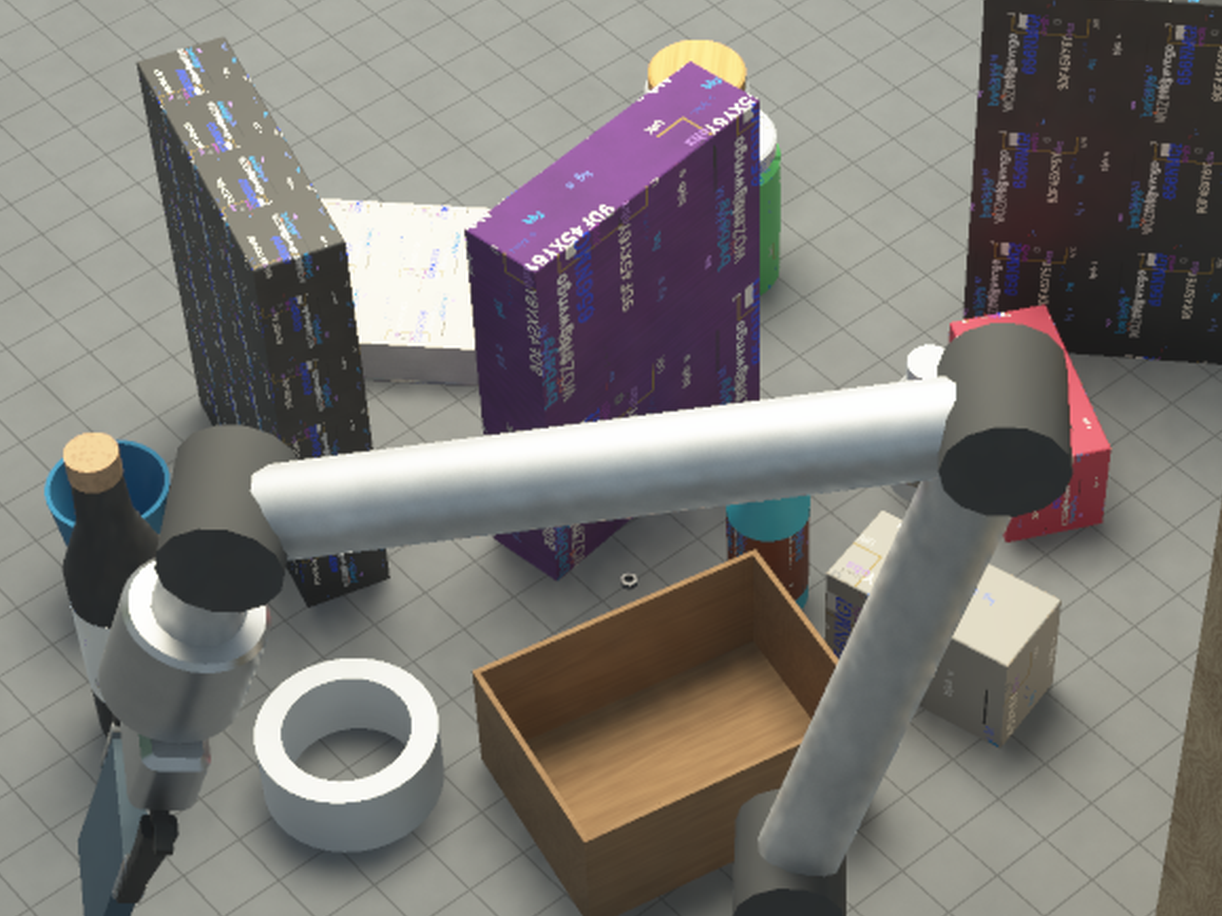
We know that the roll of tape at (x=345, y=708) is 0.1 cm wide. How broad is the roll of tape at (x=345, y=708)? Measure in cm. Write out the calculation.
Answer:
0.1 cm can't be right, so I'll go by the picture.
Depth ≈ 186.2 cm
Opposite edges: (261, 769), (440, 740)
Span in pixels = √((440 − 261)² + (769 − 740)²) = 181 px
Focal length ≈ 3220 px
Actual span = depth × span in pixels ÷ focal length = 186.2 × 181 ÷ 3220 = 10.5 cm
